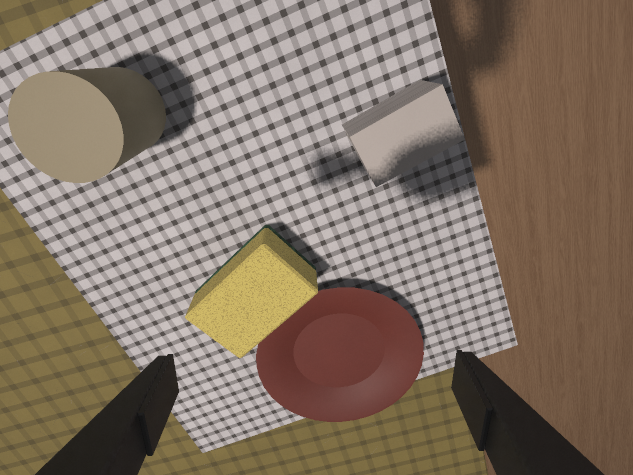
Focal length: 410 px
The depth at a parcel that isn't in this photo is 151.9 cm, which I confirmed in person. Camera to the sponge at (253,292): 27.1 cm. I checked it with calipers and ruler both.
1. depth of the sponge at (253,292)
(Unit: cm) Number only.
27.1
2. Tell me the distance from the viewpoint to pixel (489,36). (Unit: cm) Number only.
83.8
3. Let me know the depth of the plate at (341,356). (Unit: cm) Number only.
33.5
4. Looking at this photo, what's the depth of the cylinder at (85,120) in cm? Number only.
19
